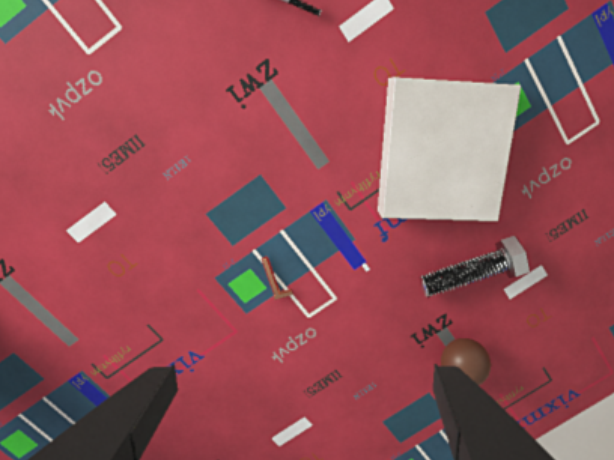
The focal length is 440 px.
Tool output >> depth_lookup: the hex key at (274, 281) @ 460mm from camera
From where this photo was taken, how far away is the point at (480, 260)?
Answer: 438mm
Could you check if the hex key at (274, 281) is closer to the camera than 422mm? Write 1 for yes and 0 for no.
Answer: 0
